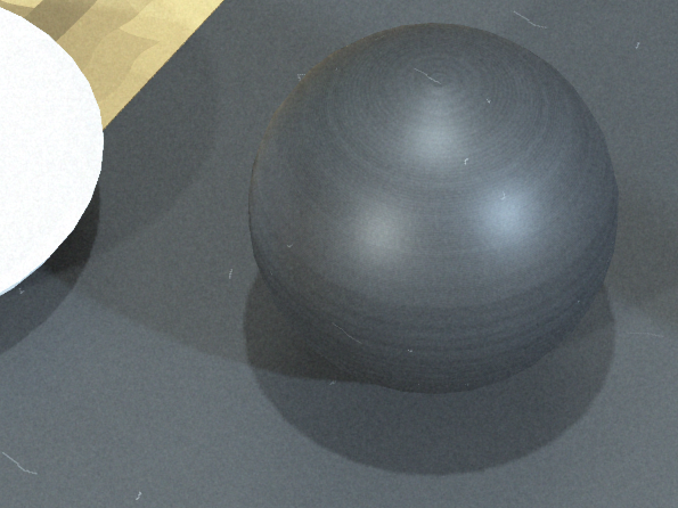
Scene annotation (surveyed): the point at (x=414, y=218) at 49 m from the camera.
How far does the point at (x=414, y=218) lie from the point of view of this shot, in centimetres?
About 48.7 cm, going by the photo. Is 49 m a typo?
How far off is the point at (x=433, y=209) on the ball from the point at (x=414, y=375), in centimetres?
3.4 cm
